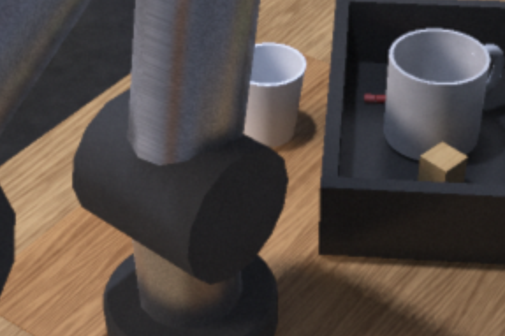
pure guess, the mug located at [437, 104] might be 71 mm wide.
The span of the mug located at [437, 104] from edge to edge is 84 mm.
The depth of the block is 926 mm.
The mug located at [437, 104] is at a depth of 925 mm.
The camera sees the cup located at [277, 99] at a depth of 950 mm.
